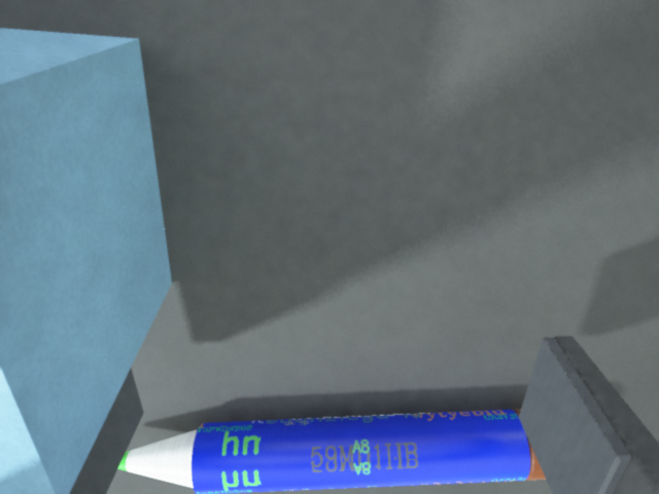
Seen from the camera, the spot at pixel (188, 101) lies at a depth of 8 centimetres.
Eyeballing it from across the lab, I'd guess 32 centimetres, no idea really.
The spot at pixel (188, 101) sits 8 centimetres from the camera.
